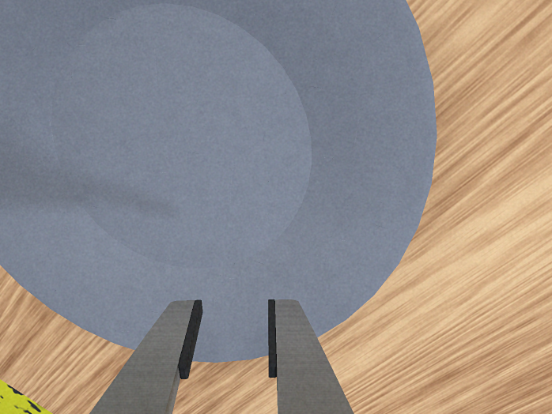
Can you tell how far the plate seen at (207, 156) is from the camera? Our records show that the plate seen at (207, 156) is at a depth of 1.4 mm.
1.4 mm can't be right. It looks like about 139 mm.
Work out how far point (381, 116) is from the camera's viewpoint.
About 116 mm.
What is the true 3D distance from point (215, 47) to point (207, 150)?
About 36 mm.
